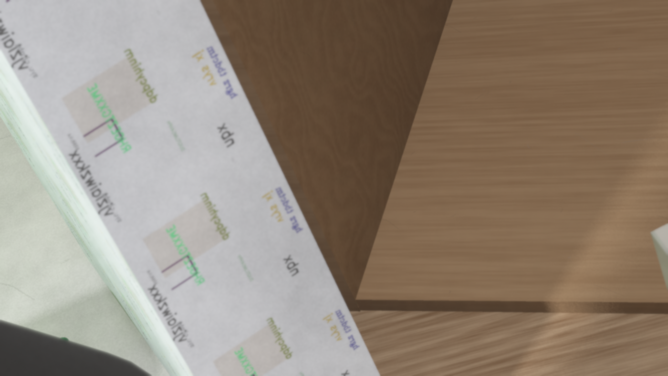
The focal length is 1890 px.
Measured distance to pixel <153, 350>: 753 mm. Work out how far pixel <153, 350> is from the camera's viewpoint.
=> It's 753 mm, as stated.
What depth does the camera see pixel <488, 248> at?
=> 737 mm from the camera.
